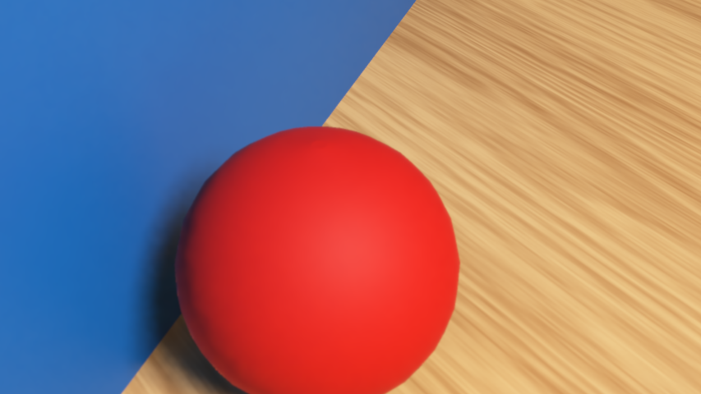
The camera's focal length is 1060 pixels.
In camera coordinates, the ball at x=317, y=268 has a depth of 160 mm.
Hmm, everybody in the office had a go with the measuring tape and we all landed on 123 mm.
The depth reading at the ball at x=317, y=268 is 123 mm.
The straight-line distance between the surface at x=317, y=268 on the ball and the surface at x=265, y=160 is 17 mm.
